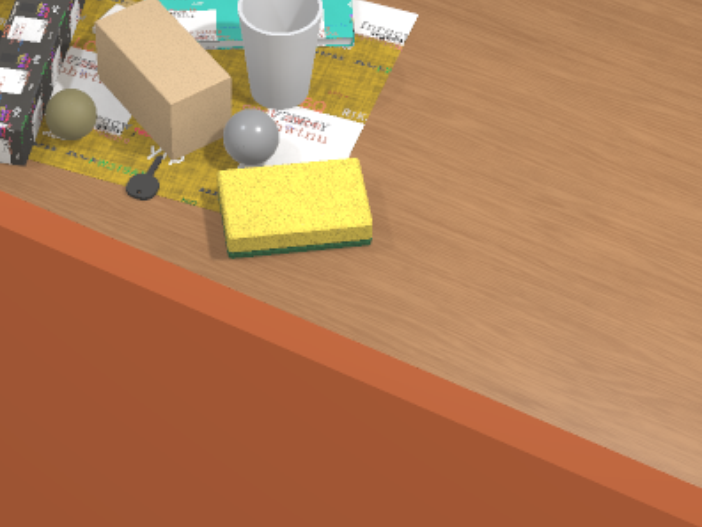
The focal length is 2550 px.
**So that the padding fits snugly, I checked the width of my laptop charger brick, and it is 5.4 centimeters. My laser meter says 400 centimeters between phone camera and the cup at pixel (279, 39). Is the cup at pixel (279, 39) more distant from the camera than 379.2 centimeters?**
yes

